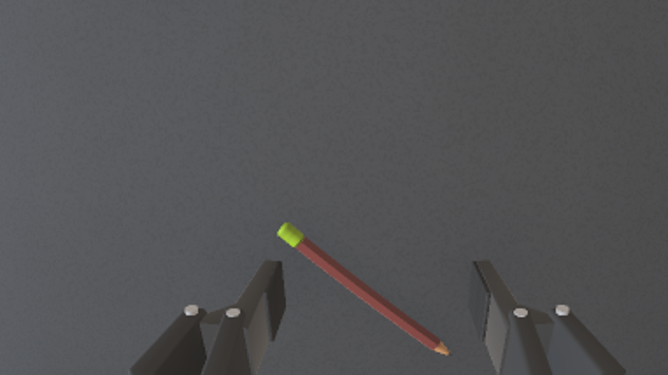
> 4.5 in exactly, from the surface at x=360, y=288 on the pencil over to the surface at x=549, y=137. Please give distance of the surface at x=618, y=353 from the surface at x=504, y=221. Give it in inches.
5 in
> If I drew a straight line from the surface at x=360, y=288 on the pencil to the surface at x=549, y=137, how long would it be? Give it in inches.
4.5 in
